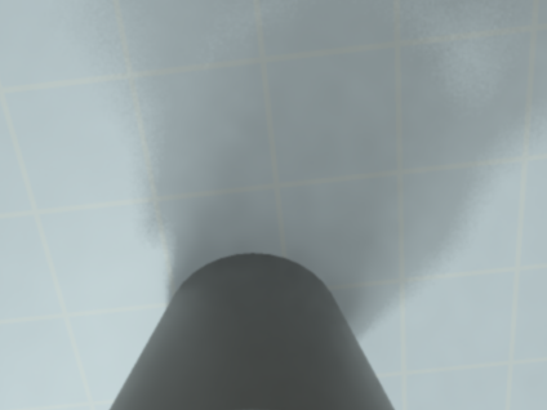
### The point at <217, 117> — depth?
Roughly 17.1 cm

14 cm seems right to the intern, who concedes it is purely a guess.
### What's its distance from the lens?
Roughly 17.1 cm

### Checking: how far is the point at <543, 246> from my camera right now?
Roughly 18.9 cm

